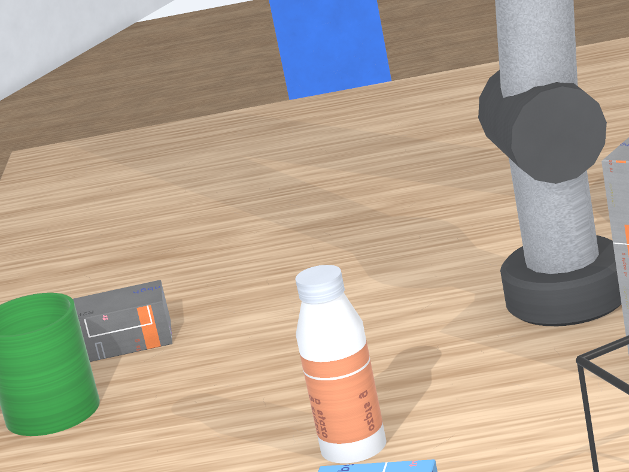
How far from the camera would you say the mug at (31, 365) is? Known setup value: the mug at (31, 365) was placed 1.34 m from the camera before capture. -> 1.34 m
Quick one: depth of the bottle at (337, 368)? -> 1.21 m
